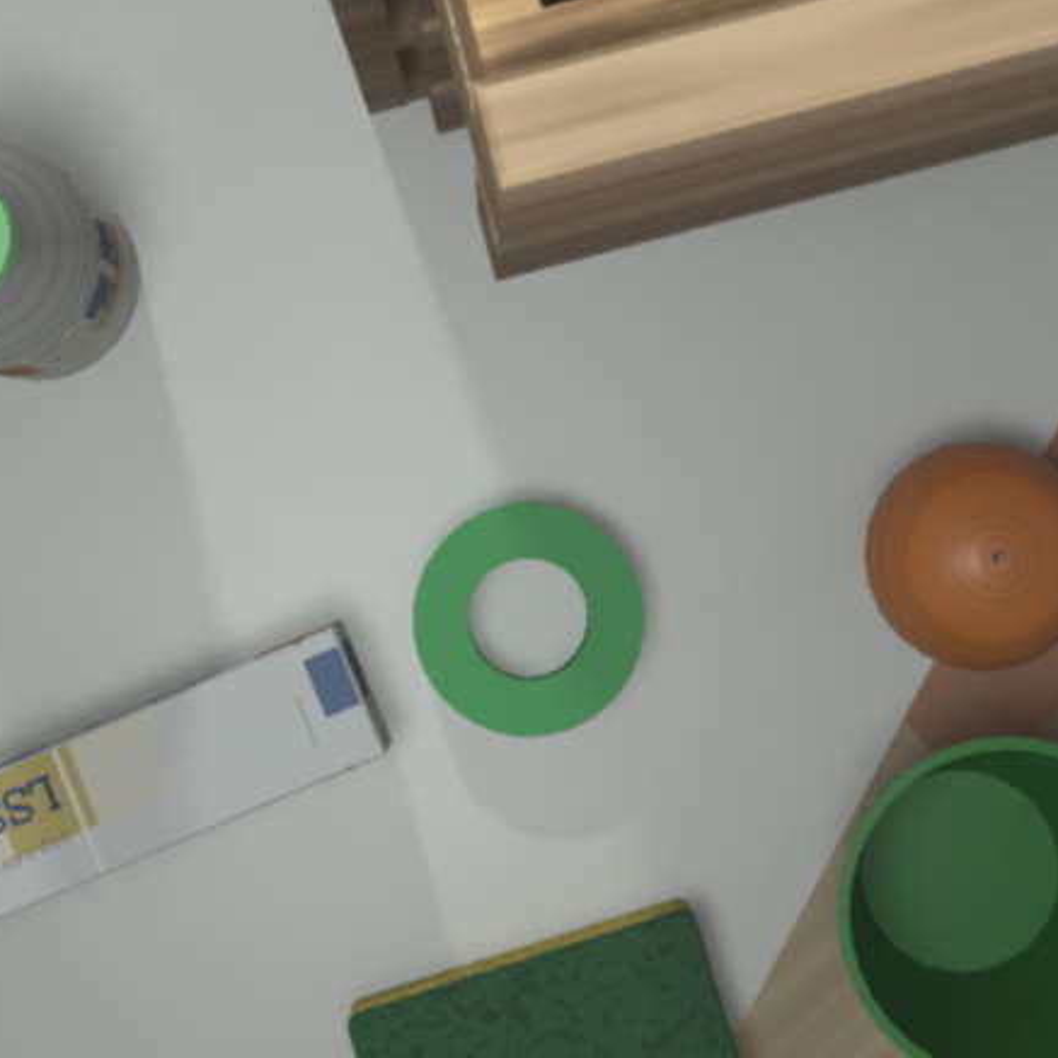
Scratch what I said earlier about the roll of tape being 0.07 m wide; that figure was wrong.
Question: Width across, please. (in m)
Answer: 0.06 m

